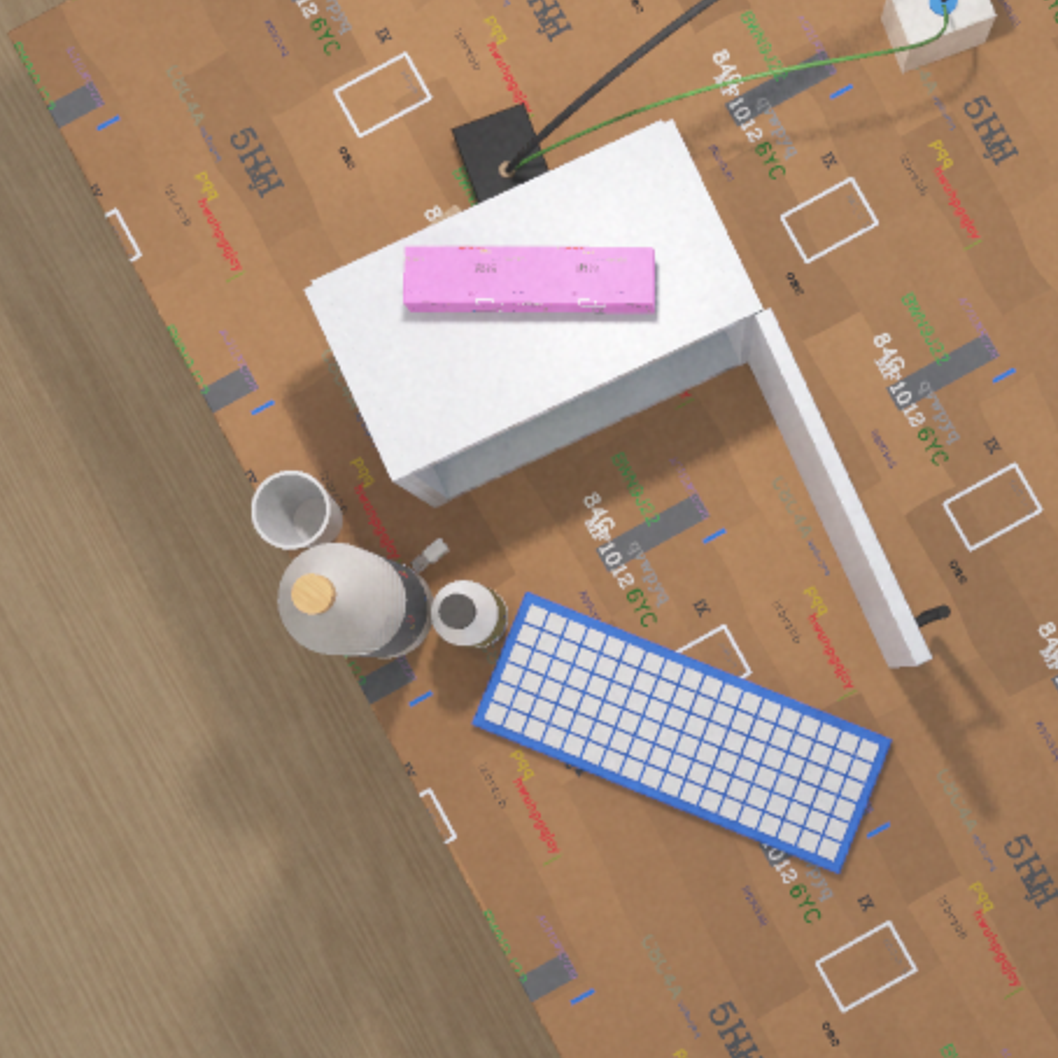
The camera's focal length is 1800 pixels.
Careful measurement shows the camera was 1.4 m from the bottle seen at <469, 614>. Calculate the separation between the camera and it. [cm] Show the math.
Depth = 140.0 cm (as stated)
No estimate is needed, so the answer is 140.0 cm.
